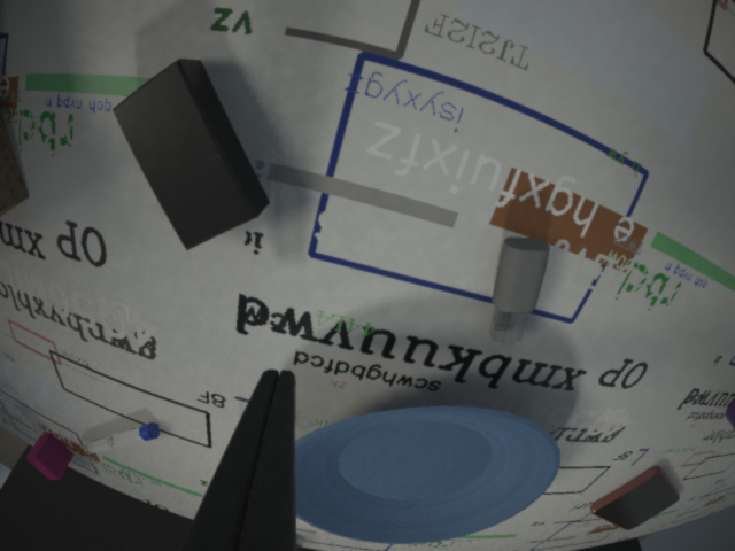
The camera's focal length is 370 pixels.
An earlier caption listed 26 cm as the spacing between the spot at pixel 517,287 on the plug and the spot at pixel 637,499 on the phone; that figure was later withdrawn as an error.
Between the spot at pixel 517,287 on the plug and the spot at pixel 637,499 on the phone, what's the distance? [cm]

They're about 29 cm apart.

